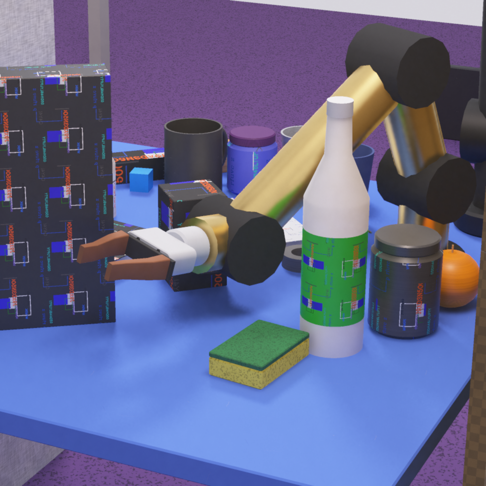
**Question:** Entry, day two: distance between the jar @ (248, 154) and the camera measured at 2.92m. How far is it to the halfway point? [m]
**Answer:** It works out to 1.46m.

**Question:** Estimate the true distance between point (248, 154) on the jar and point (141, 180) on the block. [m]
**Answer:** I get 0.24m.

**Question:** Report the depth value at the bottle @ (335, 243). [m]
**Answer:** Depth: 2.17m.

